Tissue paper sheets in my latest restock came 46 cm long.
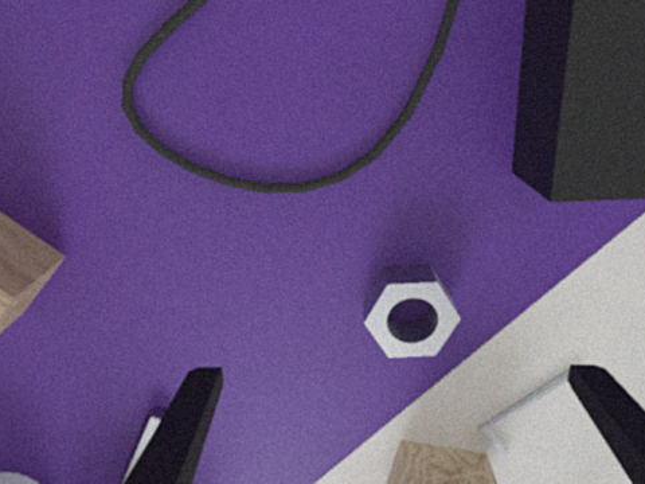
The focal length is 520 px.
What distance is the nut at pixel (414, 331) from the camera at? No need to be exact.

21 cm

